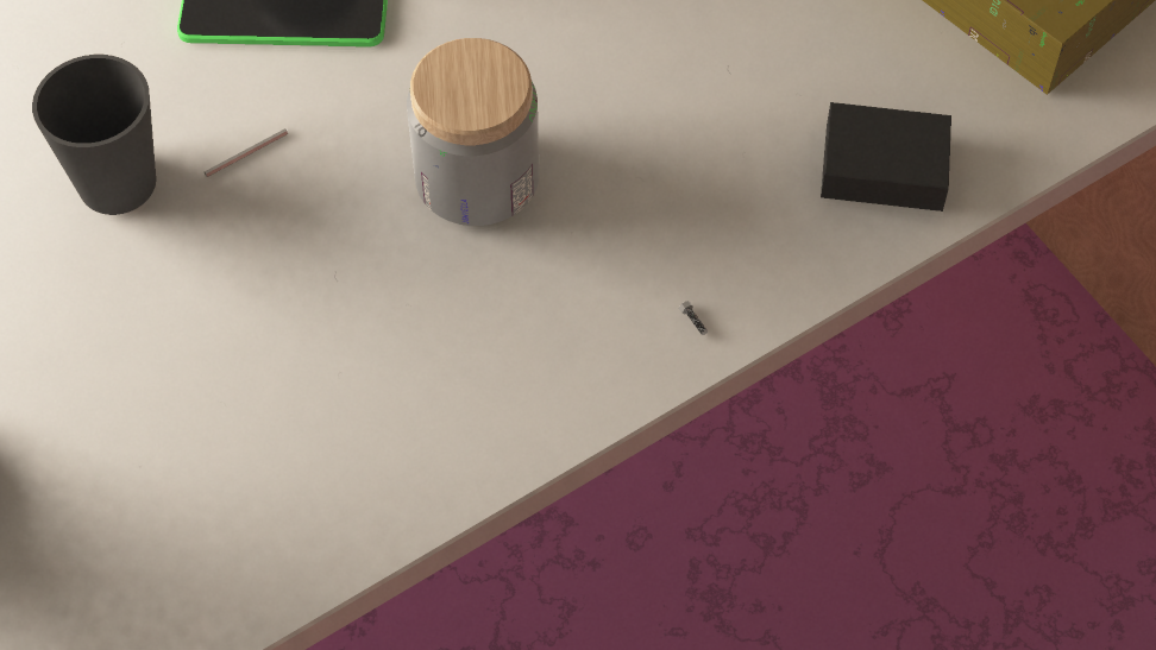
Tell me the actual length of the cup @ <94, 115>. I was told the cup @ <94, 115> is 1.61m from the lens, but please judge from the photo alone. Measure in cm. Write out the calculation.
Depth ≈ 135.0 cm
Opposite edges: (66, 60), (148, 197)
Span in pixels = √((148 − 66)² + (197 − 60)²) = 160 px
Focal length ≈ 2090 px
Physical span = depth × span in pixels ÷ focal length = 135.0 × 160 ÷ 2090 = 10.3 cm
